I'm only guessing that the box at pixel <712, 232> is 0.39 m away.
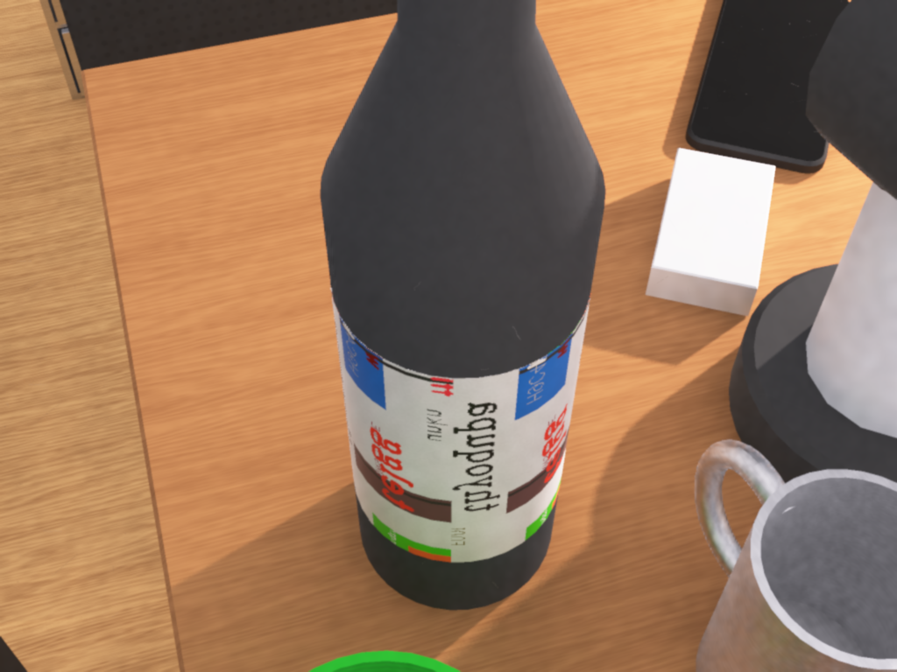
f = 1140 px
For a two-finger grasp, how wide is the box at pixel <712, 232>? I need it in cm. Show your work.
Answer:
Depth ≈ 52.0 cm
Edges: (661, 220), (763, 241)
Size in pixels = sqrt((763 - 661)^2 + (241 - 220)^2) = 104 px
Actual size = depth * size in pixels / focal length = 52.0 * 104 / 1140 = 4.7 cm
